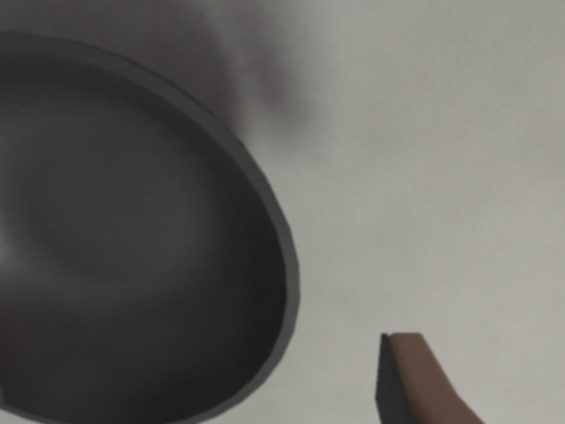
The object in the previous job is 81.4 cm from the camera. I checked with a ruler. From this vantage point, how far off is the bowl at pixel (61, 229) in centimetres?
15.8 cm.
